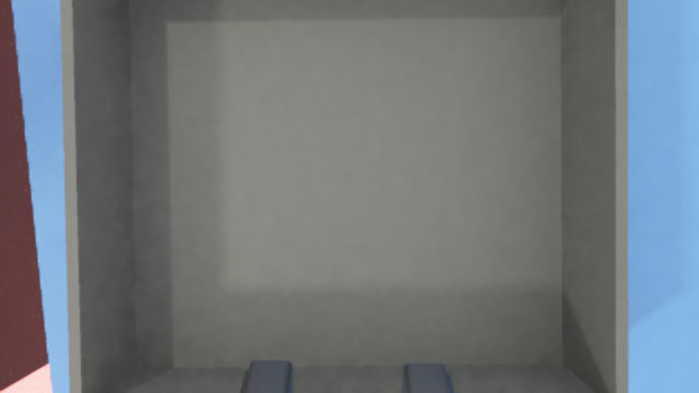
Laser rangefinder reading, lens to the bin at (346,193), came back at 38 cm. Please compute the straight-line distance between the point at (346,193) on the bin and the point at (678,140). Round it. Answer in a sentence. A string stretched from the point at (346,193) on the bin to the point at (678,140) would measure 26 cm.
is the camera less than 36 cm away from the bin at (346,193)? no
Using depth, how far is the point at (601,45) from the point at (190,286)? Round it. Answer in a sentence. The 3D distance between the point at (601,45) and the point at (190,286) comes to 33 cm.
